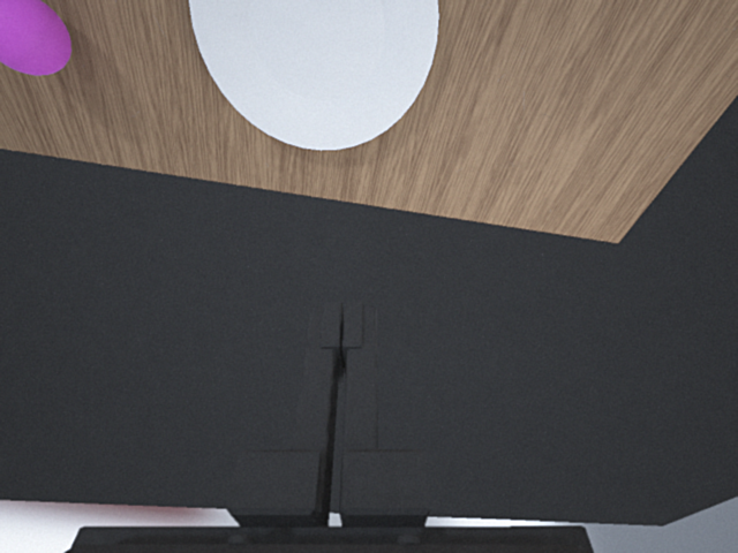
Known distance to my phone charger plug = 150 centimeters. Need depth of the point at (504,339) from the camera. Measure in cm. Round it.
201 centimeters
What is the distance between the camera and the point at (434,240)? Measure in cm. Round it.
155 centimeters
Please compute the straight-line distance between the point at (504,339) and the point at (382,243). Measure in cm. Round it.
93 centimeters
